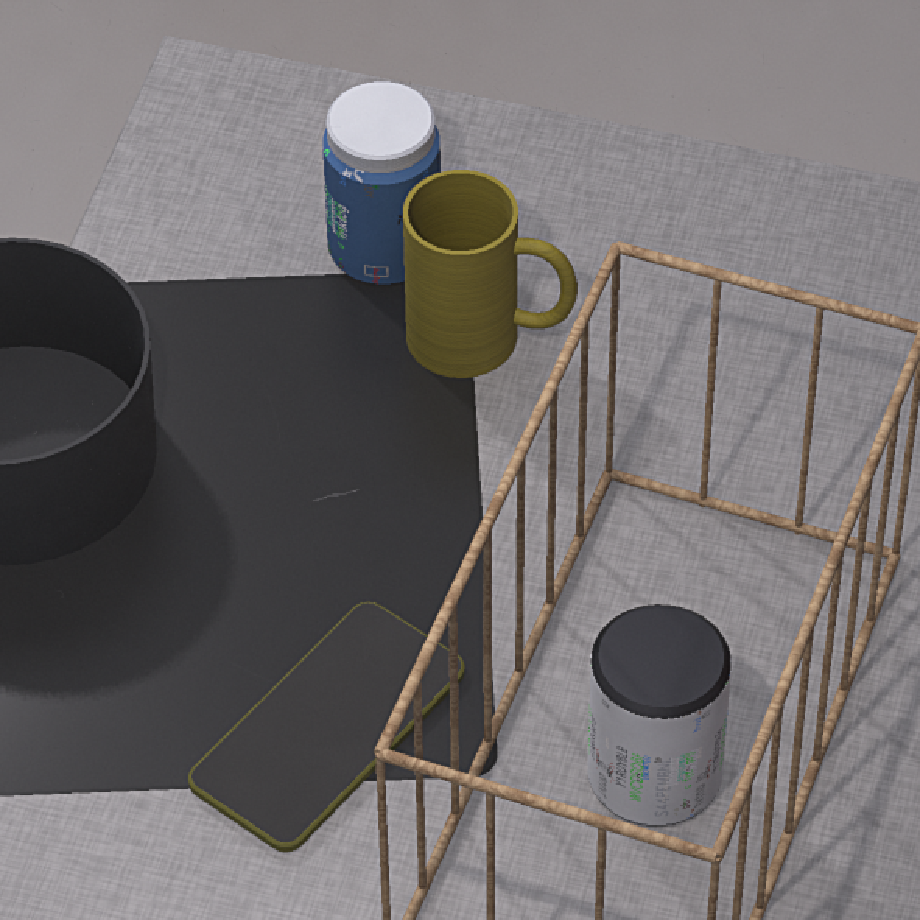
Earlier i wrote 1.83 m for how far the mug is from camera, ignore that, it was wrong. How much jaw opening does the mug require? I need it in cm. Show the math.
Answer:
Distance ≈ 228.0 cm
Edges: (406, 275), (574, 270)
Span in pixels = √((574 − 406)² + (275 − 270)²) = 168 px
Focal length ≈ 3920 px
Actual span = distance × span in pixels / focal length = 228.0 × 168 / 3920 = 9.8 cm
